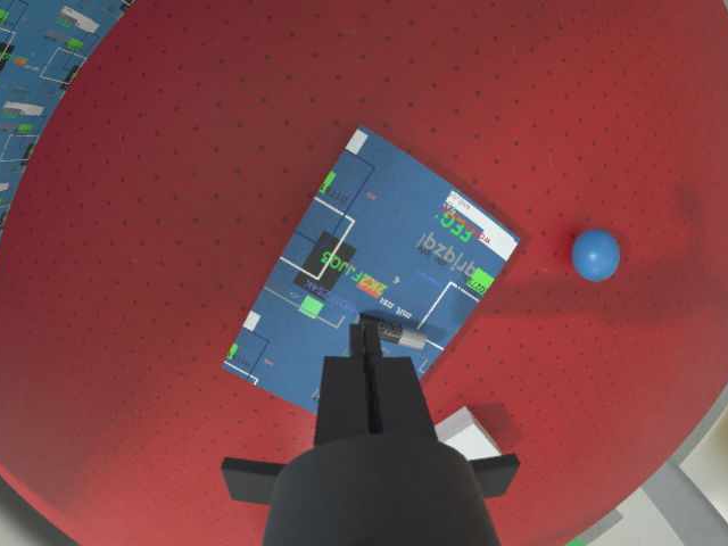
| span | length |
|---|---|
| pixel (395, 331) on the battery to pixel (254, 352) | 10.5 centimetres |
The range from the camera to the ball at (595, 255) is 20.2 centimetres.
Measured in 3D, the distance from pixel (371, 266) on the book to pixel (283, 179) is 8.3 centimetres.
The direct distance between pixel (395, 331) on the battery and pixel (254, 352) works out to 10.5 centimetres.
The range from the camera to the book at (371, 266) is 21.5 centimetres.
